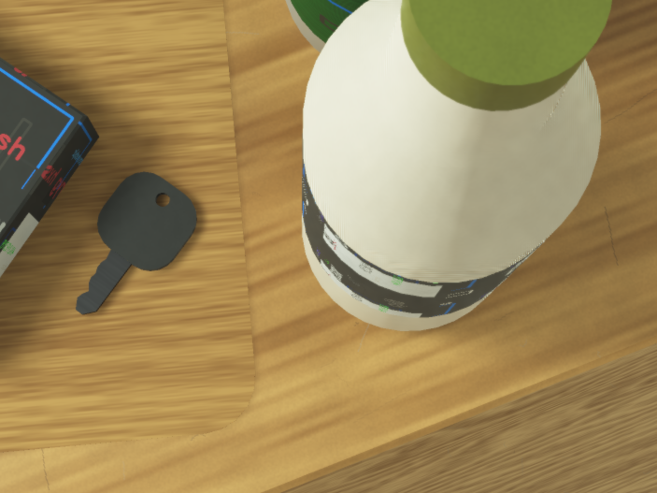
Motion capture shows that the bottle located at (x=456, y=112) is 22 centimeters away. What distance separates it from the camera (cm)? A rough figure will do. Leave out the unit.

22

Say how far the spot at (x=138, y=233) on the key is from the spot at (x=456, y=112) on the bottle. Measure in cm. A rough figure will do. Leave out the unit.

18

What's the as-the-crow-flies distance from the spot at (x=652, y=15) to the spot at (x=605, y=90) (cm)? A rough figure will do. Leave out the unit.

2

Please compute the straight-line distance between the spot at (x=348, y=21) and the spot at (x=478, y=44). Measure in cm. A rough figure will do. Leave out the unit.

8

